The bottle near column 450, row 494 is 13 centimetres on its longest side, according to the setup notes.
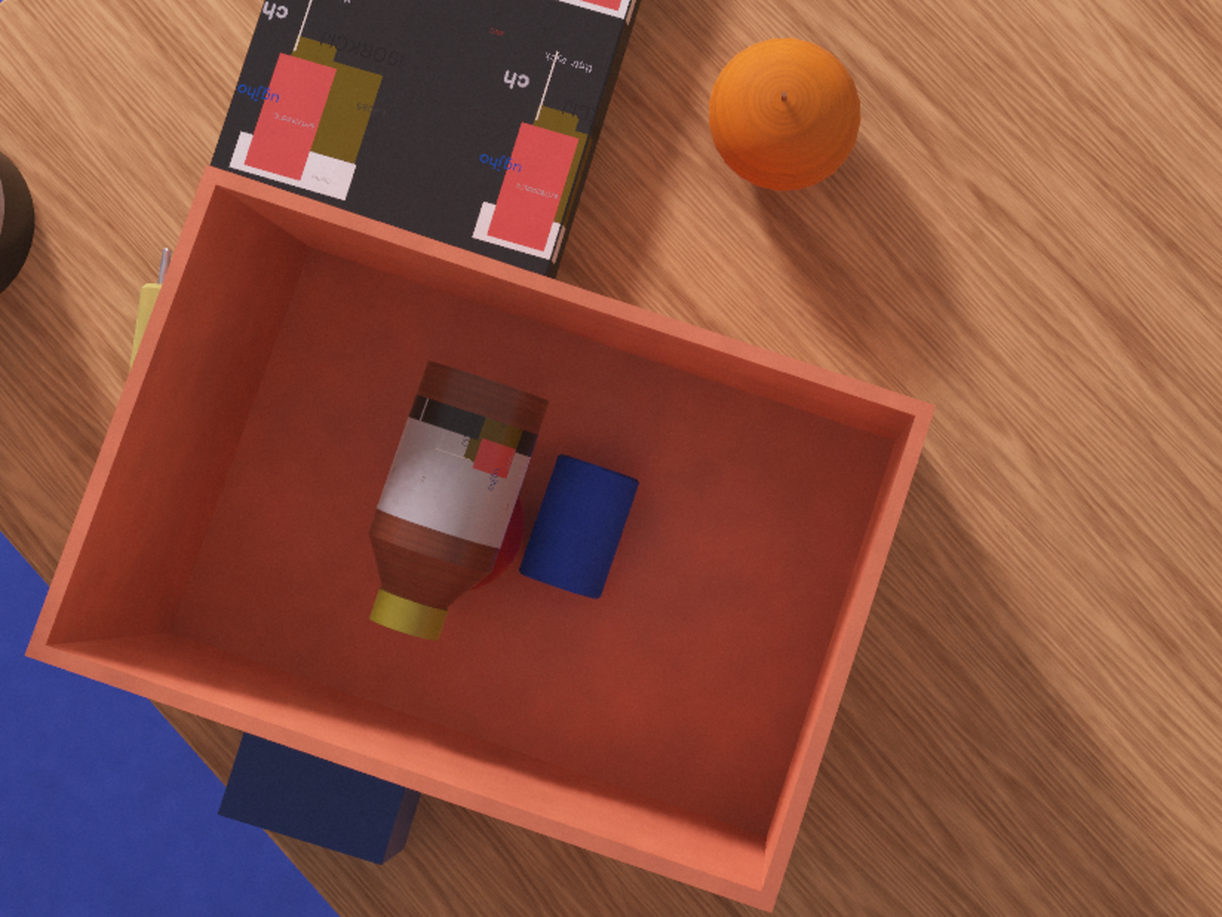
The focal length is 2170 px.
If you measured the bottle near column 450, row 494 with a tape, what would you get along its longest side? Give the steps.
Actual size = 13.0 cm, as given
There's nothing to calculate: the length is 13.0 cm.
